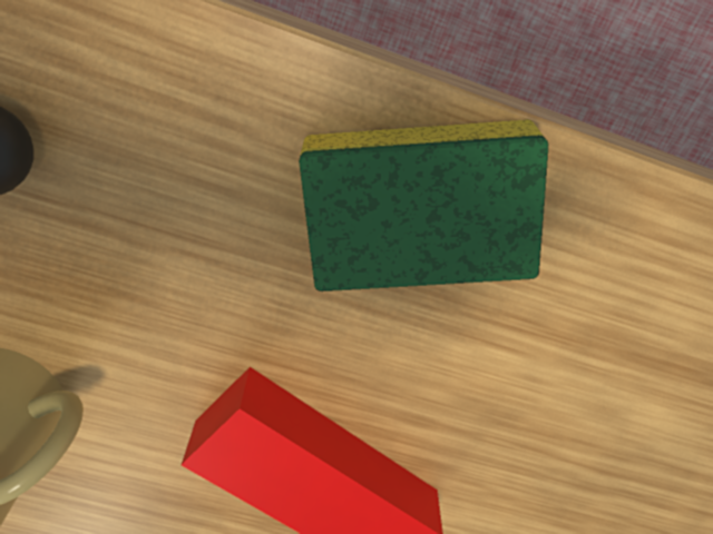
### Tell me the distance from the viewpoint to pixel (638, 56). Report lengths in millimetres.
1143 mm

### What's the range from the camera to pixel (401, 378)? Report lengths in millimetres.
350 mm

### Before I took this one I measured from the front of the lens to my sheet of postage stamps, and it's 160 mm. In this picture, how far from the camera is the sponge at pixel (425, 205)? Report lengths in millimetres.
269 mm

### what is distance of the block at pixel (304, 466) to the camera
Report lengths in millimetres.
336 mm

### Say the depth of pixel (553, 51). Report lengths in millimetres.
1141 mm

